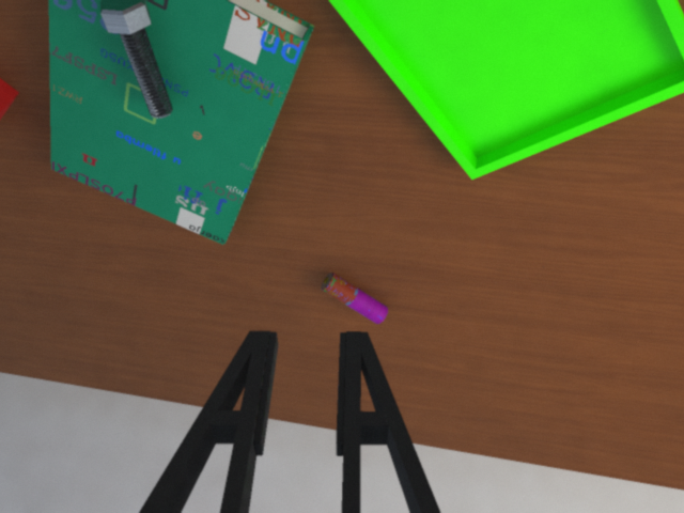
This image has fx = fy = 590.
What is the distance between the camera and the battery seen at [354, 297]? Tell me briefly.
41.1 cm from the camera.
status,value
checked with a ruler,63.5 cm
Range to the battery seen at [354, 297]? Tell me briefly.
Depth: 63.5 cm.
